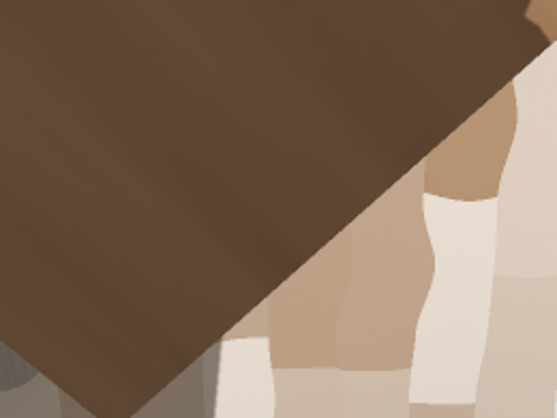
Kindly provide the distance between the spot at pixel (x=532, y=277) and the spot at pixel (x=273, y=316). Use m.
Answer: ~0.035 m
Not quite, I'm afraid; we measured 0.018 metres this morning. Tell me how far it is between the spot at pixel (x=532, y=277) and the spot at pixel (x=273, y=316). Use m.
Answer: 0.018 m
